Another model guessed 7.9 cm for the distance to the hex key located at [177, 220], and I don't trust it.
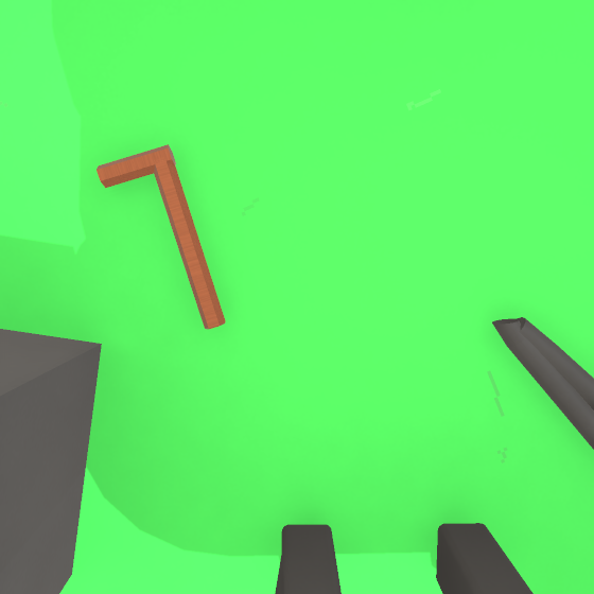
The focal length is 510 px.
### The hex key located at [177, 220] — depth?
Approx. 9.2 cm

